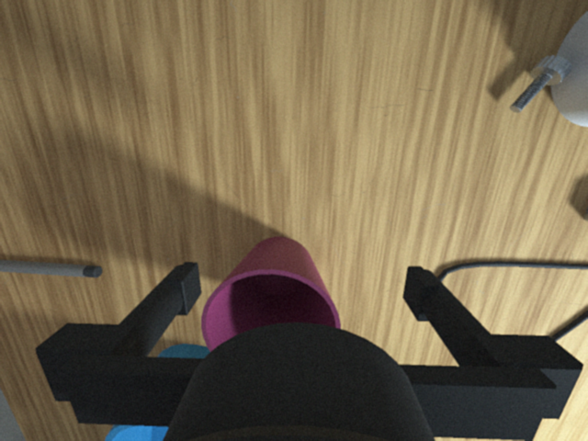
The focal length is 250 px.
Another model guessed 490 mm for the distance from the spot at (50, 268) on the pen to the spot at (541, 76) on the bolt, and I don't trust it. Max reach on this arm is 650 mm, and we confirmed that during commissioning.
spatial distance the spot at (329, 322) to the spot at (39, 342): 317 mm
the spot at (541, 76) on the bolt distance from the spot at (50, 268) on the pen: 416 mm
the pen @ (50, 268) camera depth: 228 mm
